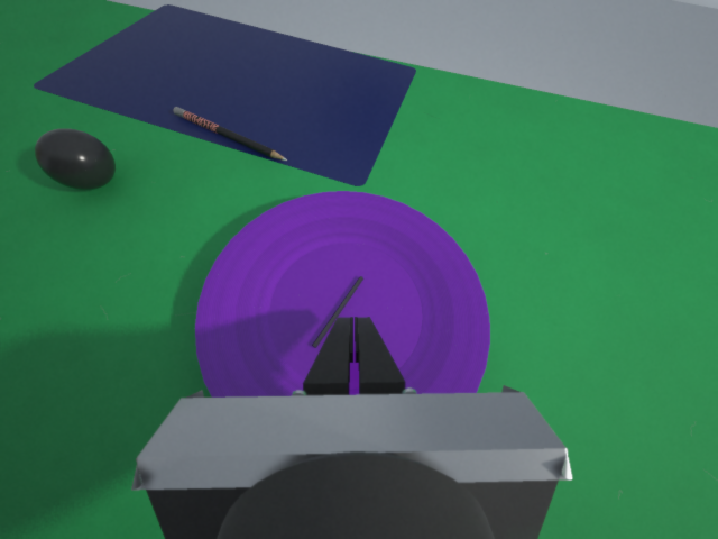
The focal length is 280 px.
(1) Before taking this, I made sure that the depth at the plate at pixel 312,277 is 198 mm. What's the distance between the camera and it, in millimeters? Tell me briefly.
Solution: Relative to the camera, the plate at pixel 312,277 sits at a depth of 198 mm.
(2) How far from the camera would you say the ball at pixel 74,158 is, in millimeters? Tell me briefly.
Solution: The camera sees the ball at pixel 74,158 at a depth of 195 mm.
